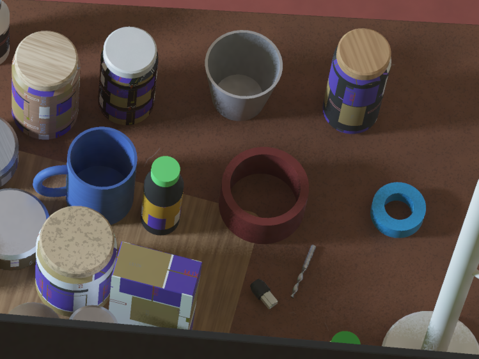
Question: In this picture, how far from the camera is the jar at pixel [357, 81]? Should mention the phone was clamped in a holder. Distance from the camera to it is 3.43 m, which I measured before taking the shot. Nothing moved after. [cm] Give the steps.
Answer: Depth ≈ 343.0 cm (your figure)
Answer: 343.0 cm
